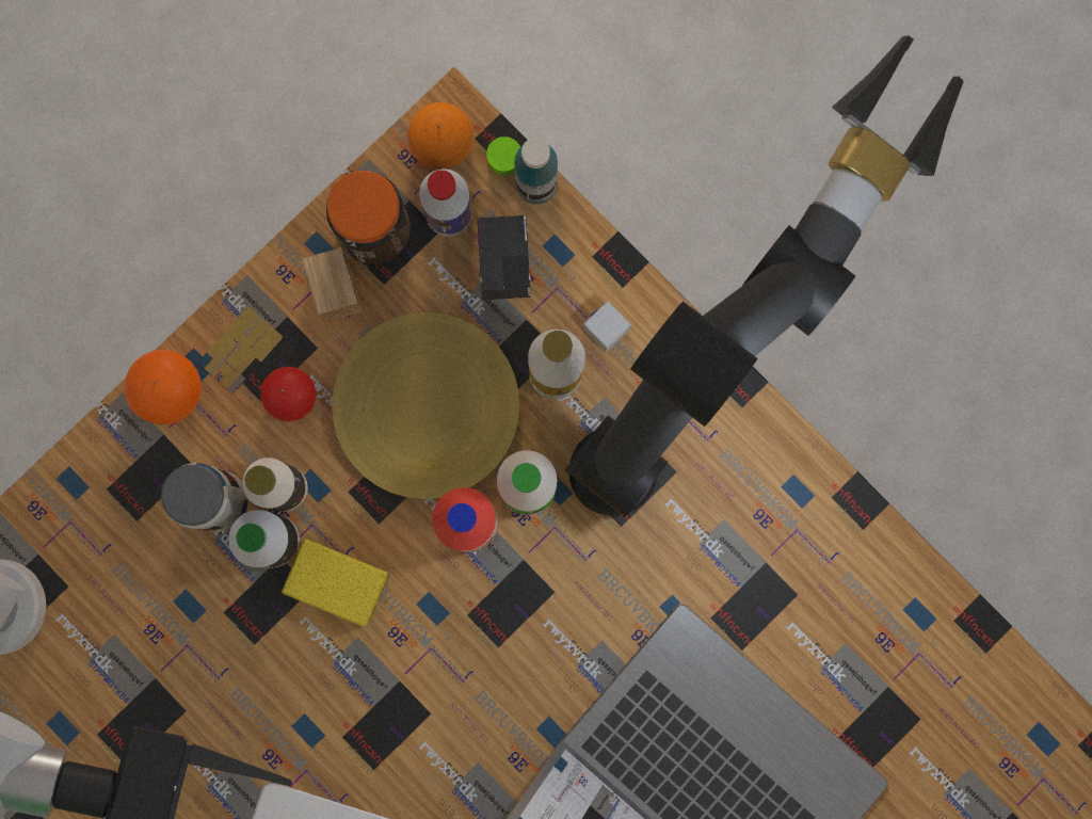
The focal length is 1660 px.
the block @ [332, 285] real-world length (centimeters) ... 7
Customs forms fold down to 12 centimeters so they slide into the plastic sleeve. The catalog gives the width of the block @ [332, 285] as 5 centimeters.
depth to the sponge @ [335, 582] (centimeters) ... 193
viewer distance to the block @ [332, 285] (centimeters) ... 195
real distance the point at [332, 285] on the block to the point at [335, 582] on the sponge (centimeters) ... 35
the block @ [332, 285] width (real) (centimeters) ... 5
